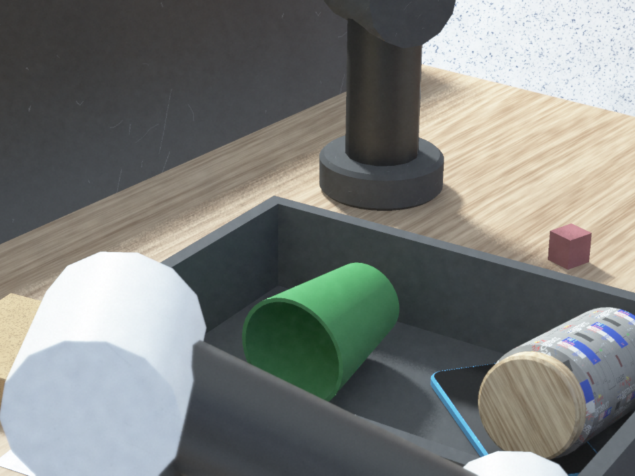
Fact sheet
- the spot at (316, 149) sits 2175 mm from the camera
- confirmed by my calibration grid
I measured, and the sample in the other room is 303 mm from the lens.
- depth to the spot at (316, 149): 2175 mm.
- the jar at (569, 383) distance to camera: 1346 mm.
